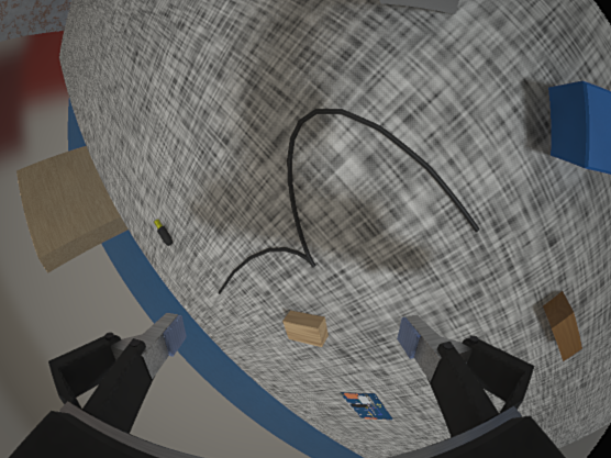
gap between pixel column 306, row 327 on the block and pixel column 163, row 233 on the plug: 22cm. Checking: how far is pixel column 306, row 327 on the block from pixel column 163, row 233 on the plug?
It comes to 22cm.
